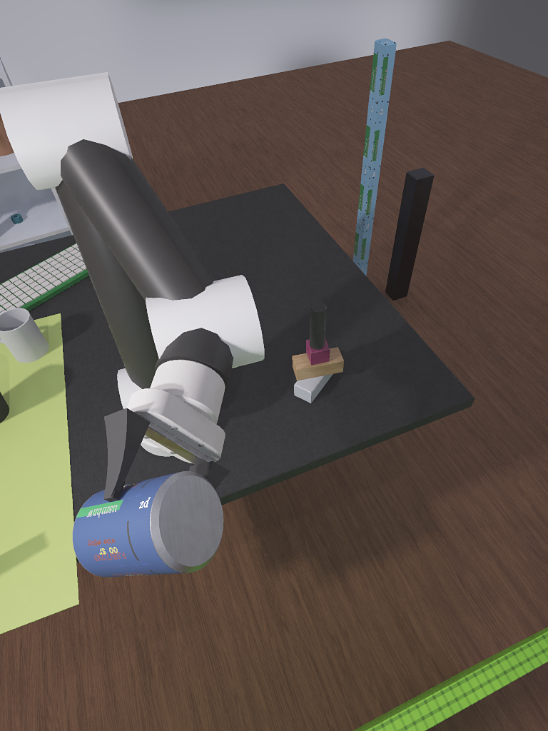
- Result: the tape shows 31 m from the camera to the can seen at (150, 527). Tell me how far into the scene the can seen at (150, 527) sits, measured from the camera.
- I think there's been a mix-up: it looks like 31.3 centimetres, not 31 m.
